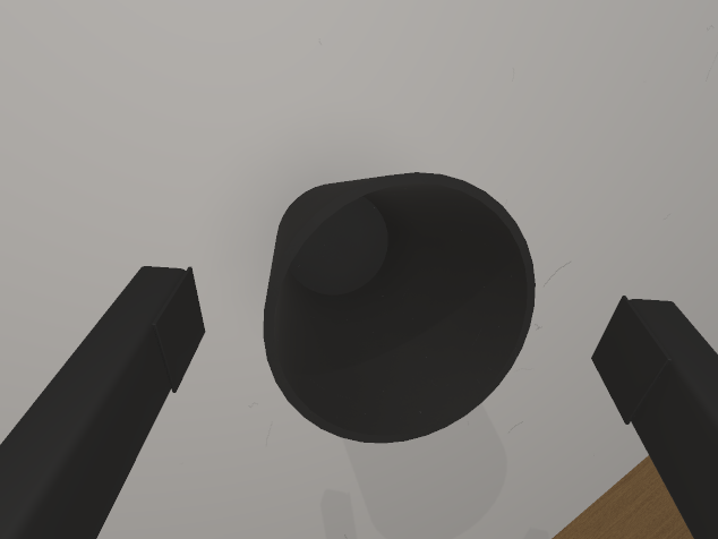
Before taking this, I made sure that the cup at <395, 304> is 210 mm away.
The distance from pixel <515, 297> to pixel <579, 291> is 162 mm.
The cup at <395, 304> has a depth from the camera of 210 mm.
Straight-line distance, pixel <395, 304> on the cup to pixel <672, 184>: 207 mm.
